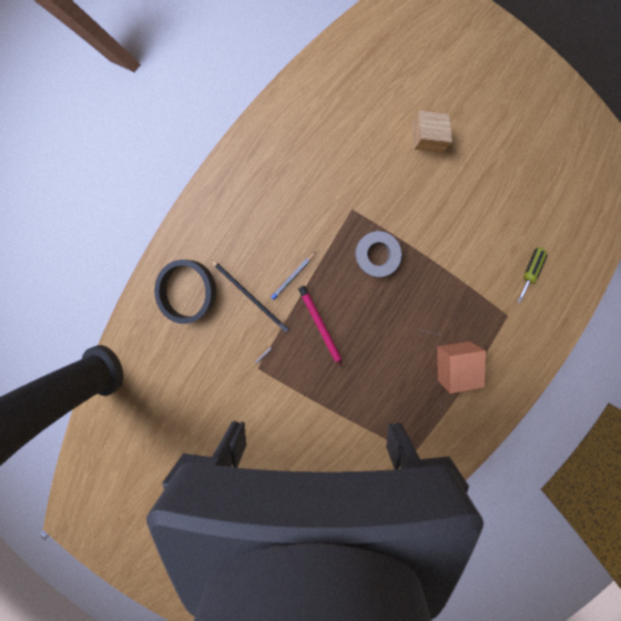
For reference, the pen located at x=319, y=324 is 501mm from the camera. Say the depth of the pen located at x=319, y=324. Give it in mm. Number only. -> 501
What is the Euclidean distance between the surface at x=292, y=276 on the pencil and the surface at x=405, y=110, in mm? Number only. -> 354
